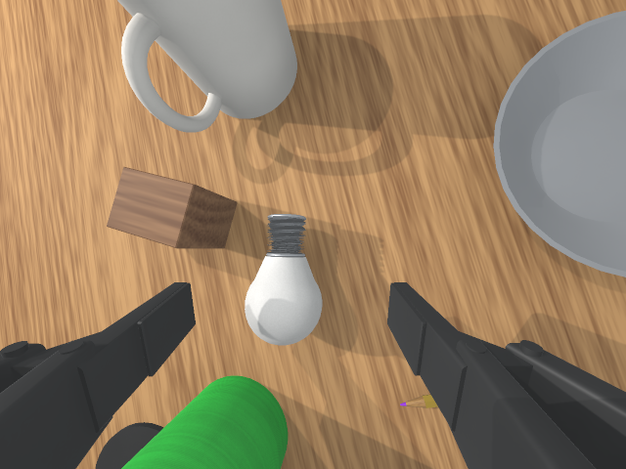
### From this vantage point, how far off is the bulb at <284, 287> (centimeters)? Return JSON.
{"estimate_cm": 12.4}

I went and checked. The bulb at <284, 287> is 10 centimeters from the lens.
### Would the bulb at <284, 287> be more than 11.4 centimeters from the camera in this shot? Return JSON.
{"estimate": false}

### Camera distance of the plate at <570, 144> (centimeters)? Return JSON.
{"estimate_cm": 11.3}

